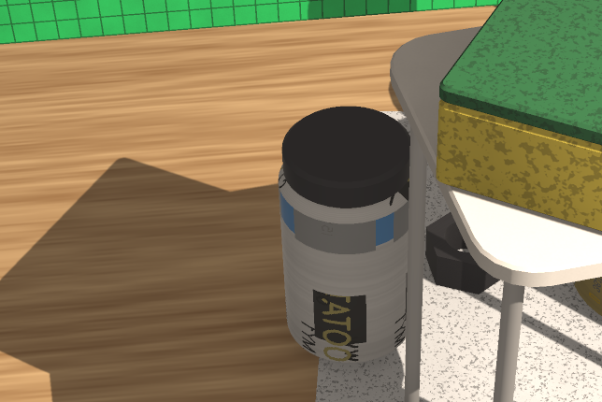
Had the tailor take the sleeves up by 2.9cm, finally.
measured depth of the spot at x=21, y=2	104.8cm.
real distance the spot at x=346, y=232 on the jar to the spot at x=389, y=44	29cm.
